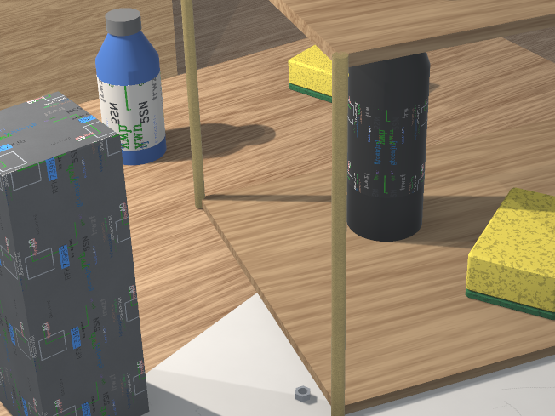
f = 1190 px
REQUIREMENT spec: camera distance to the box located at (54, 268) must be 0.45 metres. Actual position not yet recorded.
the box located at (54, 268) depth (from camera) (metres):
0.679
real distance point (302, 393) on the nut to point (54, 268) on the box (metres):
0.204
